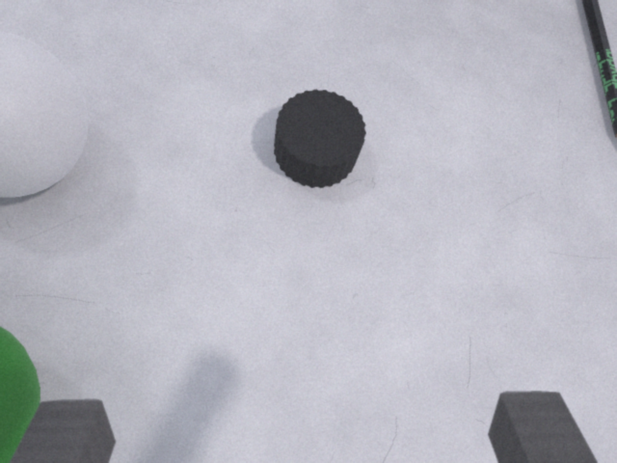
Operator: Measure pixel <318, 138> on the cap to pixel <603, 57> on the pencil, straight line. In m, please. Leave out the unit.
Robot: 0.162
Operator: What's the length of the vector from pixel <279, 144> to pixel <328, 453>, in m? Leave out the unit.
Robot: 0.117
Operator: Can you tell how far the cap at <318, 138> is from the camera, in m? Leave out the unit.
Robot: 0.201
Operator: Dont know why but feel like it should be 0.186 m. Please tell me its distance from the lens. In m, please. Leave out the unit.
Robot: 0.201
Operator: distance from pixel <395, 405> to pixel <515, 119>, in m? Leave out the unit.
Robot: 0.146
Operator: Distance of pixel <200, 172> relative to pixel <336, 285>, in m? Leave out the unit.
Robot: 0.073
